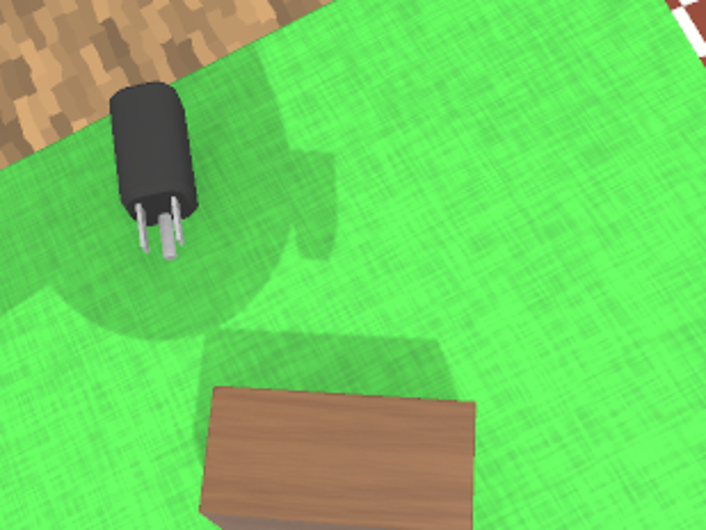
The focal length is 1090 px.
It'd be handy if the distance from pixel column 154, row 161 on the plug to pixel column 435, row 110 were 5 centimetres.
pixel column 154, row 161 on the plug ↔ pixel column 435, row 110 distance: 11 centimetres.
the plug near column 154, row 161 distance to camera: 37 centimetres.
